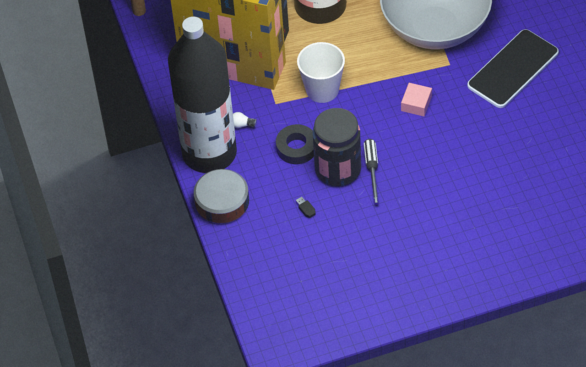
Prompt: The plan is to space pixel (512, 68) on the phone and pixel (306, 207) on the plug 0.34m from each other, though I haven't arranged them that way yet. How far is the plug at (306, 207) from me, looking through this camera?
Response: 3.03m, roughly.

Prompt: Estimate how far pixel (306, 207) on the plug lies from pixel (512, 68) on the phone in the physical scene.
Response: Roughly 0.43m.

